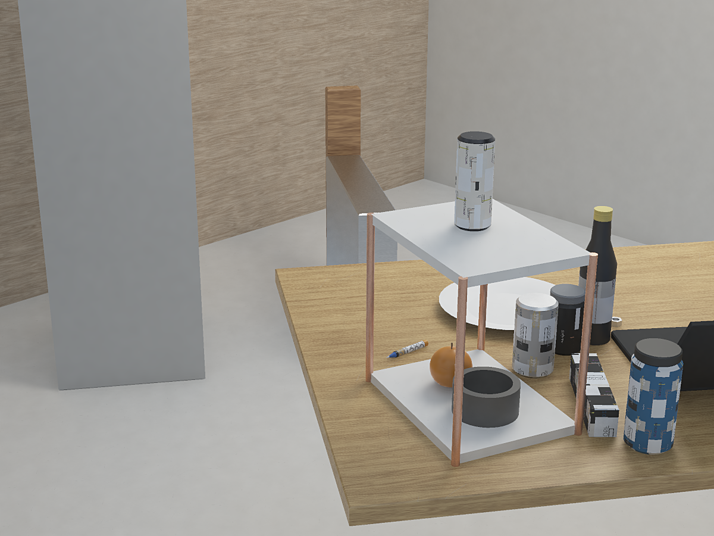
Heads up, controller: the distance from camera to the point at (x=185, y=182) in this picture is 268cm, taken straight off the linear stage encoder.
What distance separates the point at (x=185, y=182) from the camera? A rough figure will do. 268cm
